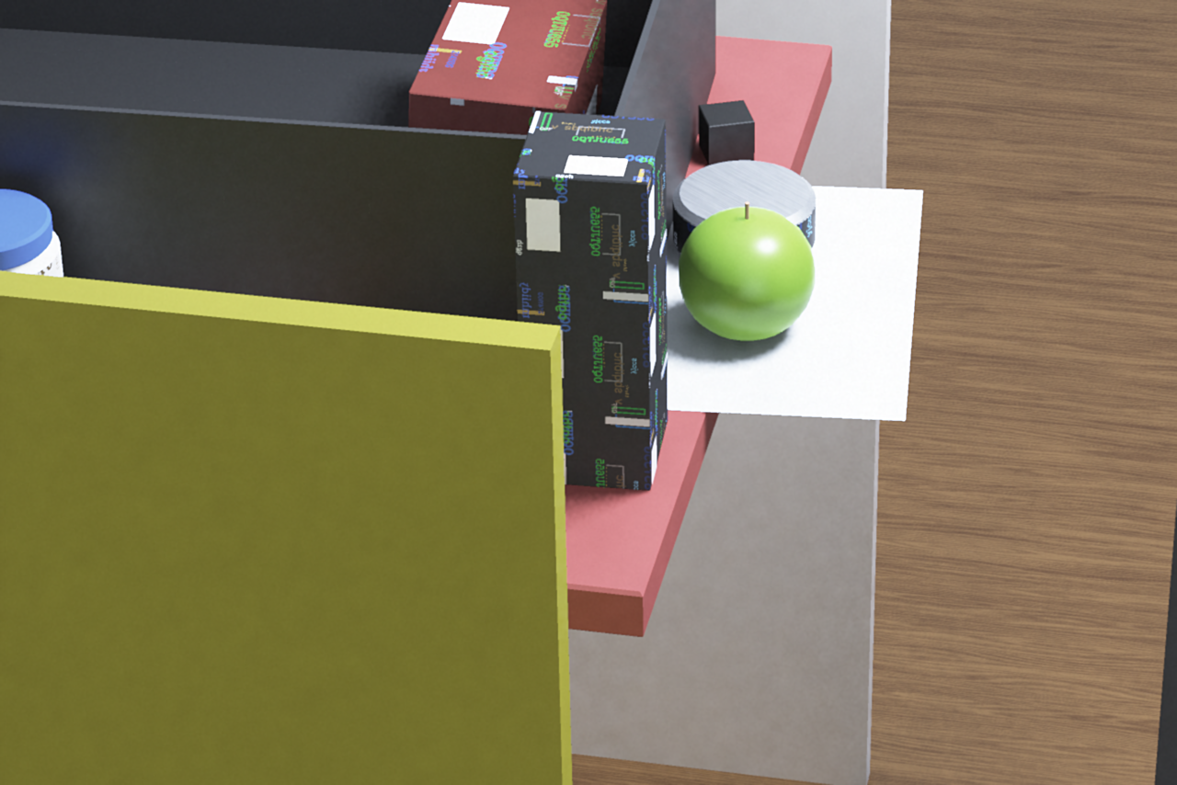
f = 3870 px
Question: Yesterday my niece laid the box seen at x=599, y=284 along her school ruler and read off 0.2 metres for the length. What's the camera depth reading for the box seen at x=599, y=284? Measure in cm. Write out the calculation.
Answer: True size: about 20.0 cm (your figure)
Edges: (589, 114), (592, 485)
Size in the image = sqrt((592 - 589)^2 + (485 - 114)^2) = 371 px
Distance = focal length * true size / size in the image = 3870 * 20.0 / 371 = 208.6 cm
